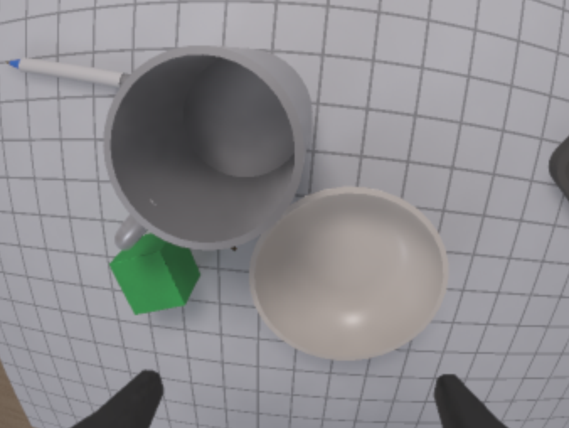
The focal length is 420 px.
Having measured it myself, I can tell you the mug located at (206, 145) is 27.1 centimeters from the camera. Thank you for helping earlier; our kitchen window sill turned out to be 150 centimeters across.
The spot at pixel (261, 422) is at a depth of 37.2 centimeters.
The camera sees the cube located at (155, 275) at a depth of 26.7 centimeters.
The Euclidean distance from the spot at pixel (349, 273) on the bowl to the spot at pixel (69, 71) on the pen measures 24.8 centimeters.
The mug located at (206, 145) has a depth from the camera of 27.1 centimeters.
